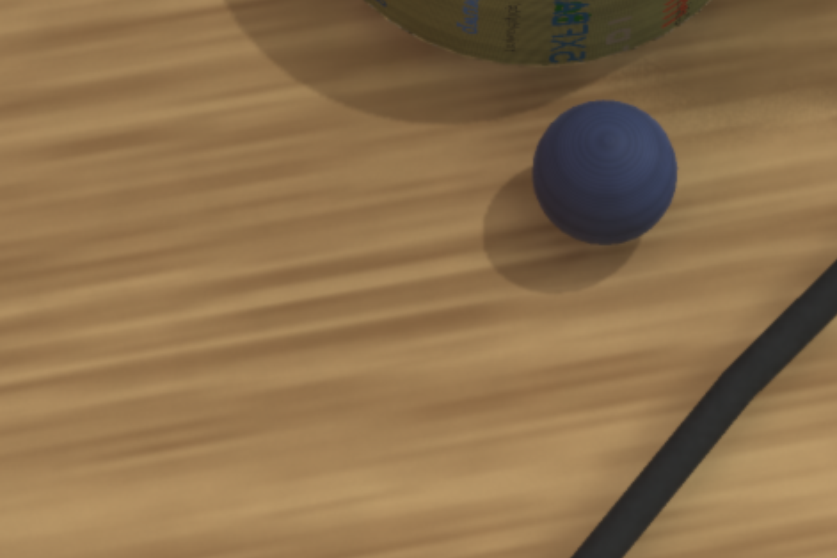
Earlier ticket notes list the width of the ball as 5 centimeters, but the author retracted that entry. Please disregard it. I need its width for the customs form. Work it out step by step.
Distance from the camera ≈ 74.3 cm
Edge pixels: (532, 172), (676, 172)
Size in pixels = 676 - 532 = 144 px
Focal length ≈ 4360 px
True size = distance from the camera · size in pixels / focal length = 74.3 · 144 / 4360 = 2.5 cm
